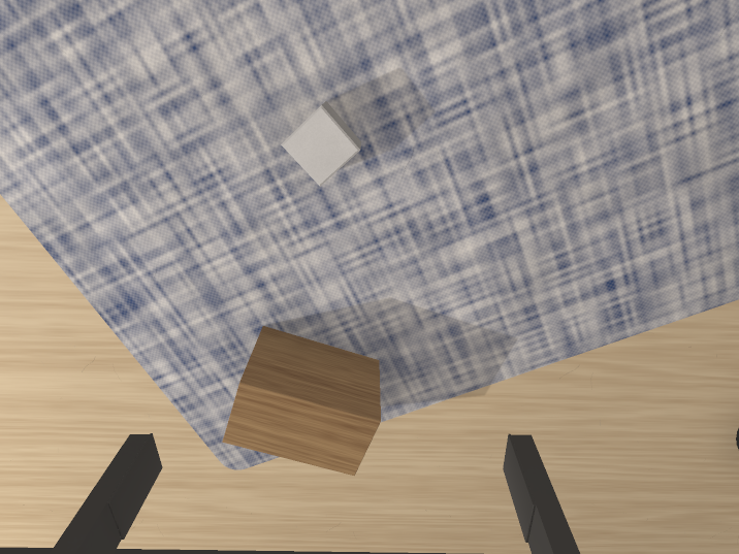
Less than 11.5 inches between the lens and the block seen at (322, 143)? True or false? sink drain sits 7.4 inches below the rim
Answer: True
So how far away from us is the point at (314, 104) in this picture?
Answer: 10.1 inches
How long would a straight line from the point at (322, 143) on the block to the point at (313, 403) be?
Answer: 5.9 inches
